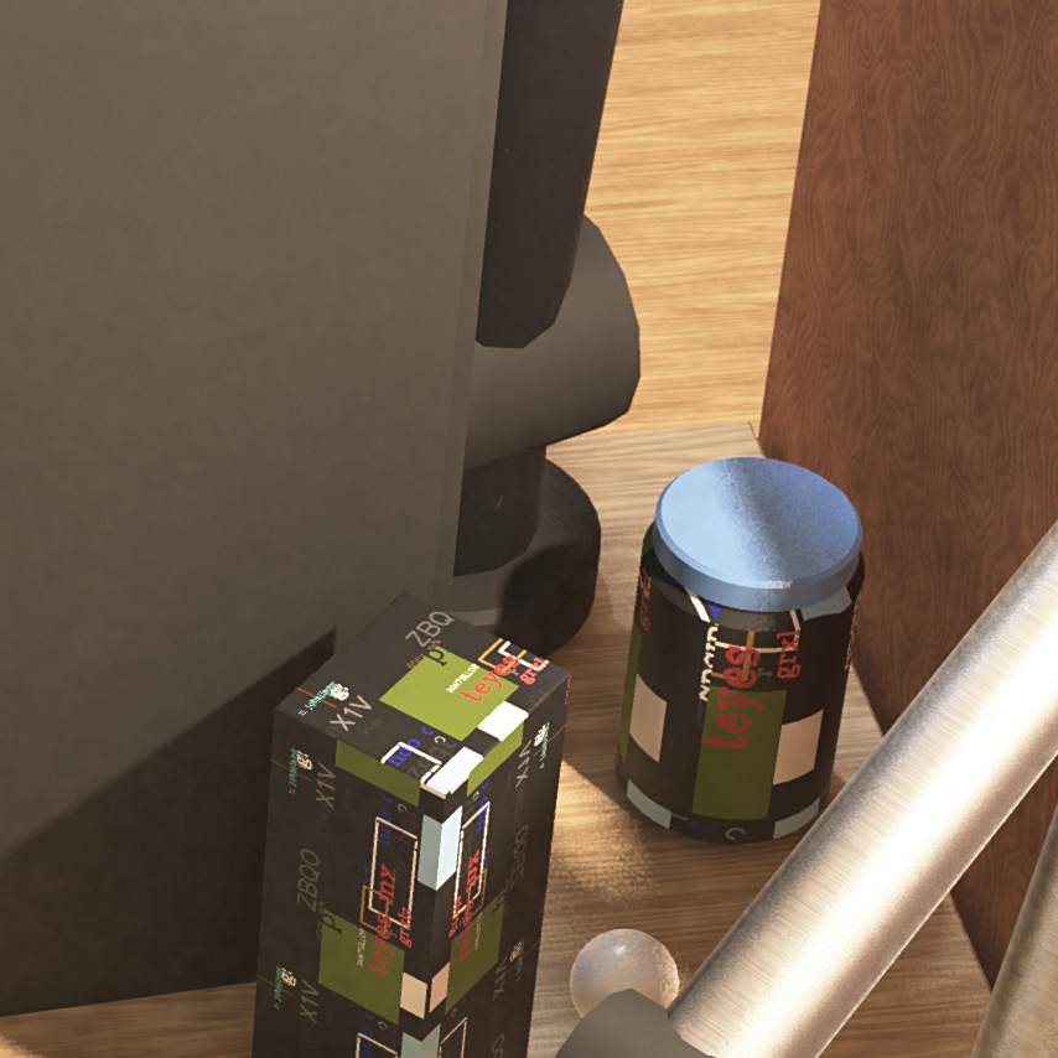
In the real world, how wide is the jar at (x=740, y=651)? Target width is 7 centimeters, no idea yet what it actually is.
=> Approx. 8 centimeters.
